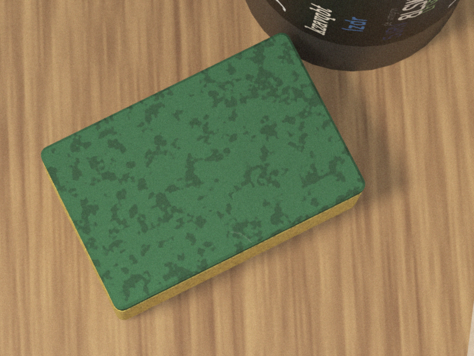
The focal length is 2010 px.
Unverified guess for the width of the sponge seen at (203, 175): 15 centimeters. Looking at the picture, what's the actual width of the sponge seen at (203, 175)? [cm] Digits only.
7
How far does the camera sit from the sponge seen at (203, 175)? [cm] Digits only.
72
